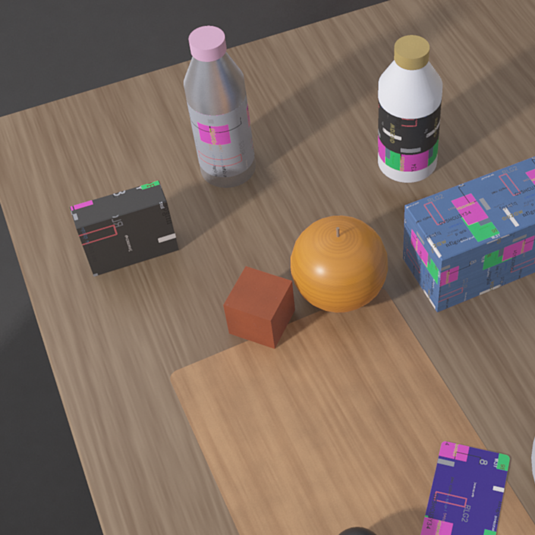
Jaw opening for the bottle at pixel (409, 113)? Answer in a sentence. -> Measured across, the bottle at pixel (409, 113) comes to 5.5 cm.
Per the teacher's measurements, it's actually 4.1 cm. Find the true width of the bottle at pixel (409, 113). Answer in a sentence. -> In reality, the bottle at pixel (409, 113) is 4.1 cm wide.
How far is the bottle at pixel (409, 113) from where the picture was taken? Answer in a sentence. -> The bottle at pixel (409, 113) is at a depth of 66.4 cm.
